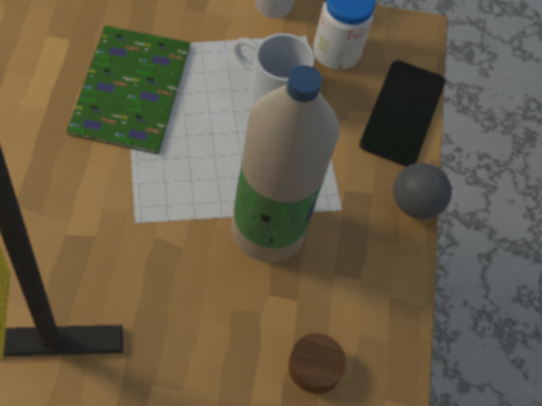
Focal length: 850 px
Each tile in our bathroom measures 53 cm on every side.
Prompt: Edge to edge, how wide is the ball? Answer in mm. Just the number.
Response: 63

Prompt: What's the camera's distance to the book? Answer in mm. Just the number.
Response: 1121

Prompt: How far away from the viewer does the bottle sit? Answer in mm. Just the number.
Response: 811

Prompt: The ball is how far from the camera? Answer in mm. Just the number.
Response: 980

